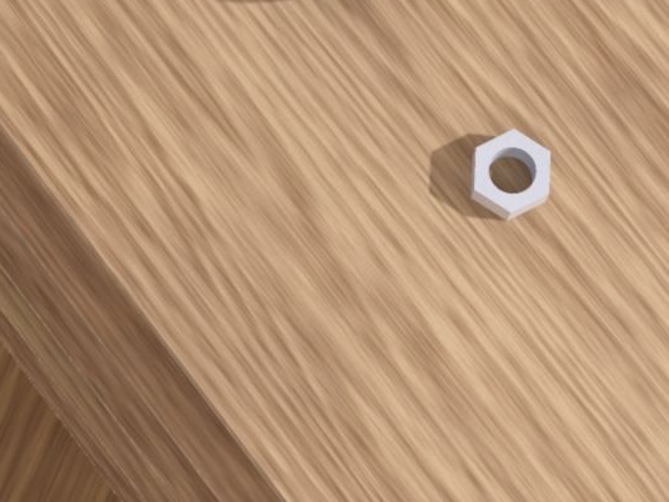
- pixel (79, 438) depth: 47.4 inches
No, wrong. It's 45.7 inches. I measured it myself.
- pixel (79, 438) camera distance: 45.7 inches
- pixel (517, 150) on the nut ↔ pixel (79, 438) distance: 22.2 inches
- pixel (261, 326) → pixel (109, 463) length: 21.7 inches
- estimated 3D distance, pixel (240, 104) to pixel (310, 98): 0.6 inches
